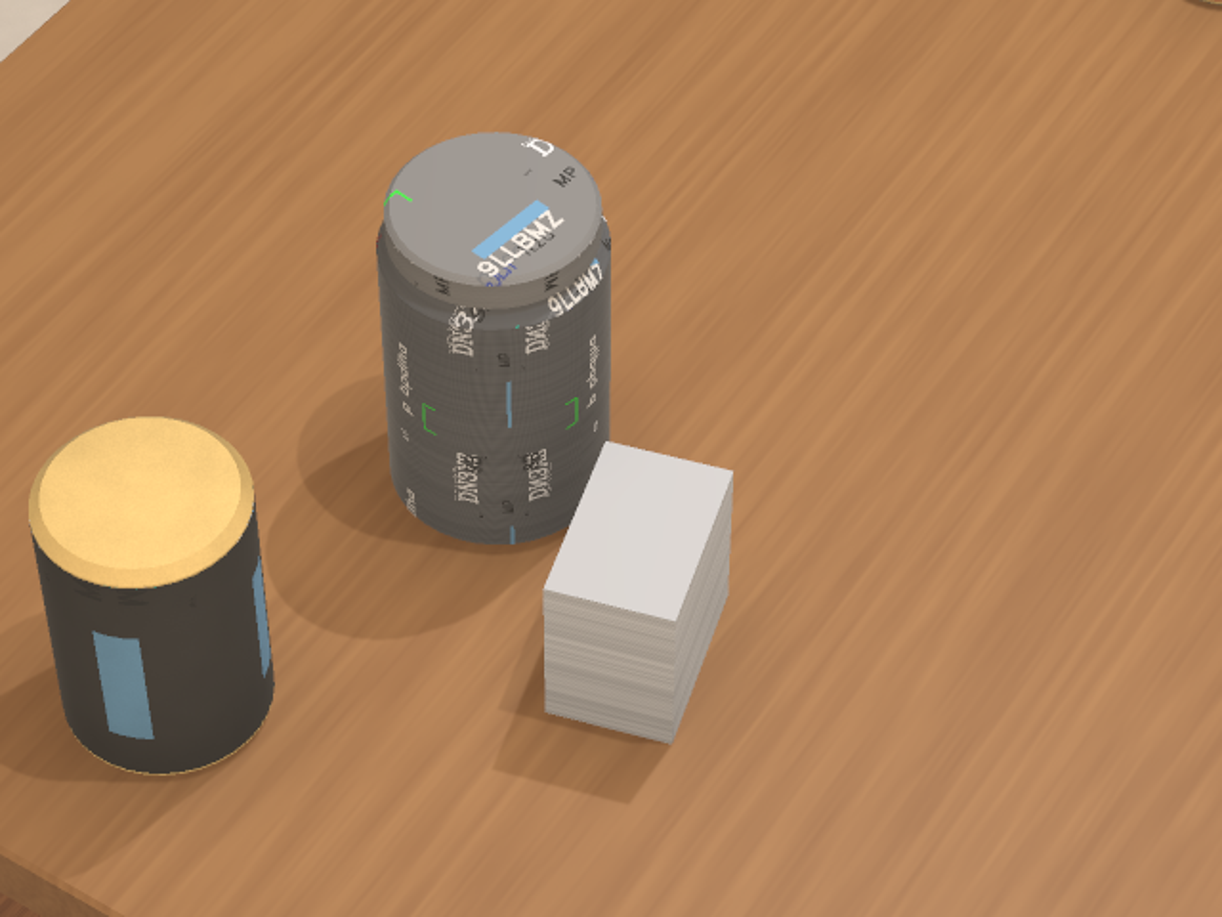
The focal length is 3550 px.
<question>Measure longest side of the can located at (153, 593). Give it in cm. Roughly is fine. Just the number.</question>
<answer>13</answer>
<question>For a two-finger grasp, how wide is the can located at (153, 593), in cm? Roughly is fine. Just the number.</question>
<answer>7</answer>
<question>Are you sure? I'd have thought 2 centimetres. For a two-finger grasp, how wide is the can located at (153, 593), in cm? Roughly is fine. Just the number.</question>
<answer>7</answer>
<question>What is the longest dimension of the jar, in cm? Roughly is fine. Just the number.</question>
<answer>15</answer>
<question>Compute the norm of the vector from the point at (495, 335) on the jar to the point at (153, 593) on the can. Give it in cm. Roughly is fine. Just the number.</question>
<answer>15</answer>
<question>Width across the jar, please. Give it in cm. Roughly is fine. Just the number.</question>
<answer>8</answer>
